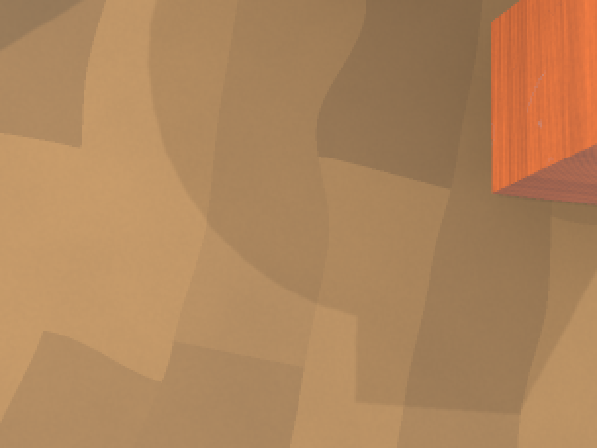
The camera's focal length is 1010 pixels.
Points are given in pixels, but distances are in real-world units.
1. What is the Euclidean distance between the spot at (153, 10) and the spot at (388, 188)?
roughly 0.052 metres
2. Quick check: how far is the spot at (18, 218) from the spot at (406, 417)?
roughly 0.075 metres
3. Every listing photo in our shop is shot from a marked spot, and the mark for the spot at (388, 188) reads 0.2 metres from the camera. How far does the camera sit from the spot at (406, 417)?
roughly 0.19 metres
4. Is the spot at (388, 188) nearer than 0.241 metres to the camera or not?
yes
